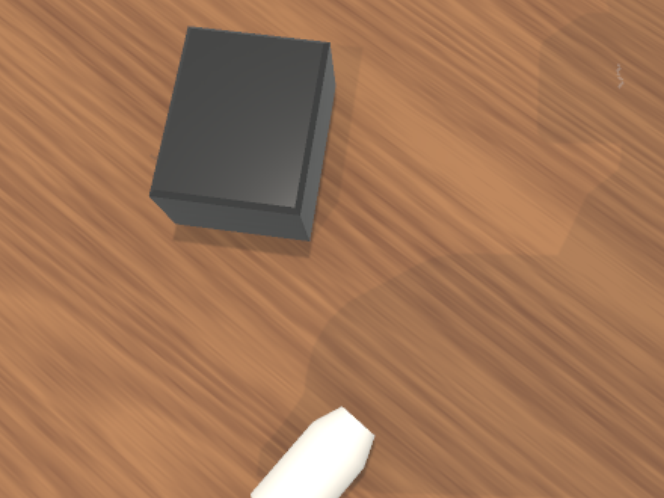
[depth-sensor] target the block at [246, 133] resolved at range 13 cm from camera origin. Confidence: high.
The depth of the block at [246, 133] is 13 cm.
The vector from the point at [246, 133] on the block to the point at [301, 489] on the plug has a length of 6 cm.
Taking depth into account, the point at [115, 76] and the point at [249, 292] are 6 cm apart.
